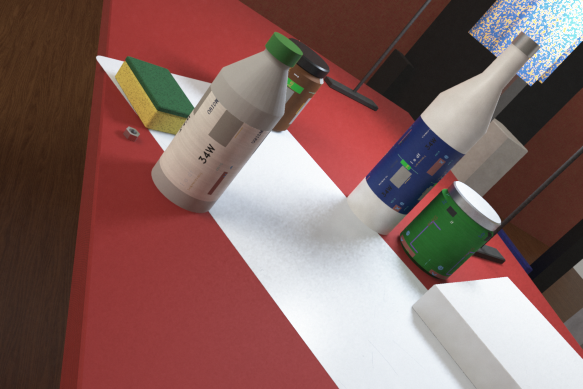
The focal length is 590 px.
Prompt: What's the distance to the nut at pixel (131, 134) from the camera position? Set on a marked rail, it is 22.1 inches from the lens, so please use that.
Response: 22.1 inches

